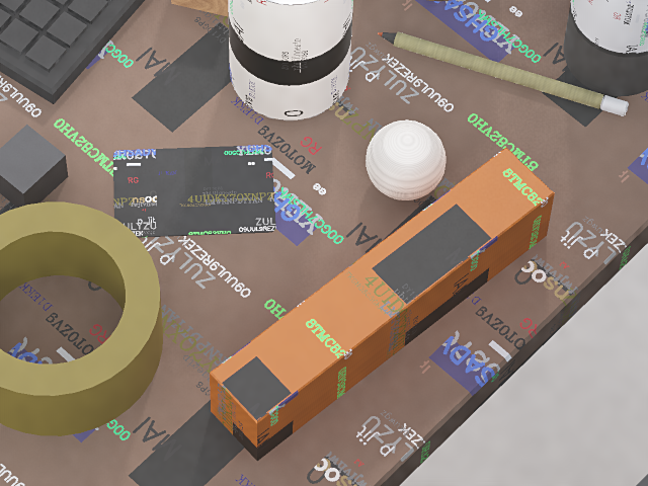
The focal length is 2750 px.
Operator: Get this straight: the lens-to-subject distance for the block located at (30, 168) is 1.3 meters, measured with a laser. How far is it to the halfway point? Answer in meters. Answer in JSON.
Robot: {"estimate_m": 0.65}
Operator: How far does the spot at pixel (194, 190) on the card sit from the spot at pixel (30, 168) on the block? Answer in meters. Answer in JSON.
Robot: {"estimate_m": 0.08}
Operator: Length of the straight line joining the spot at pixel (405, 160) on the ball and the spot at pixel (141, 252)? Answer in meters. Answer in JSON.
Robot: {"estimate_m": 0.13}
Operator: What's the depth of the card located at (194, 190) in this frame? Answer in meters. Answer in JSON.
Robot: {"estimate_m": 1.32}
